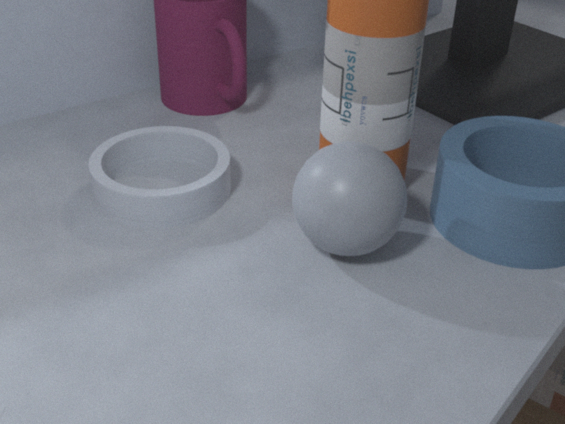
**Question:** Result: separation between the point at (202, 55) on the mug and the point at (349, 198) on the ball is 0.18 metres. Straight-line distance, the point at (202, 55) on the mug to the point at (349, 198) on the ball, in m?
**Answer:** 0.18

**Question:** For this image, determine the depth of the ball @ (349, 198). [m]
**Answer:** 0.326

